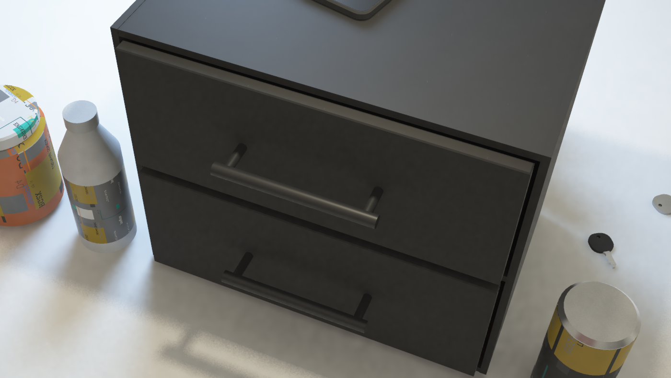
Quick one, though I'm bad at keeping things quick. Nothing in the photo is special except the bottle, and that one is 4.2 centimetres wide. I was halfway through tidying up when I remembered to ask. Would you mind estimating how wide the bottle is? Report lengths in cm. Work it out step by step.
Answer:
Actual size ≈ 4.2 cm (as stated)
No estimate is needed, so the answer is 4.2 cm.
